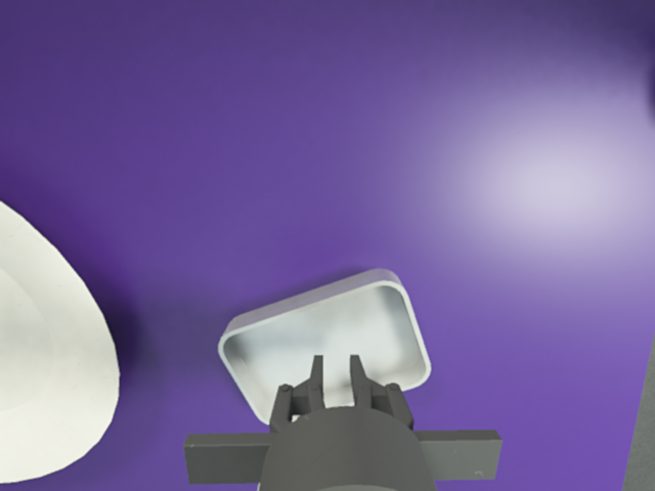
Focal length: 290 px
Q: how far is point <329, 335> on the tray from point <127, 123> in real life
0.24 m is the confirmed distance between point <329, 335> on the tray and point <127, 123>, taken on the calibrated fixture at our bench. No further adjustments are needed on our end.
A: No need to estimate: it's 0.24 m.
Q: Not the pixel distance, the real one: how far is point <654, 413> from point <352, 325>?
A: I get 2.409 m.
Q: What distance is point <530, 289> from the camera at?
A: The depth is 0.267 m.
